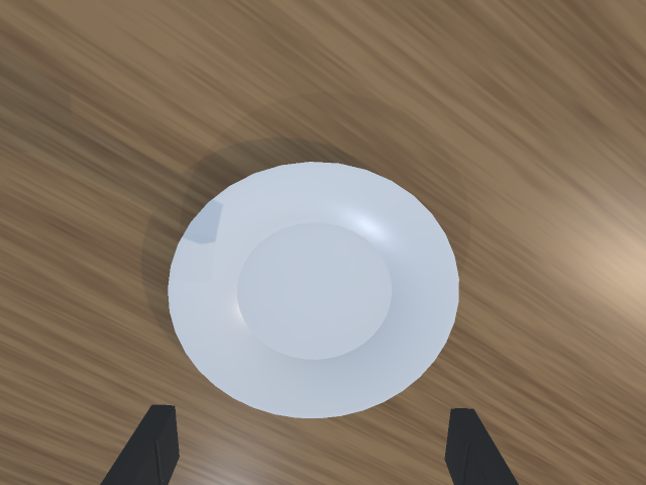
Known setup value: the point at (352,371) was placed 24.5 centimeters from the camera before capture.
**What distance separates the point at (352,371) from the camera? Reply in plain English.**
Depth: 24.5 centimeters.

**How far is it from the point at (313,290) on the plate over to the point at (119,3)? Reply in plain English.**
Straight line: 15.8 centimeters.

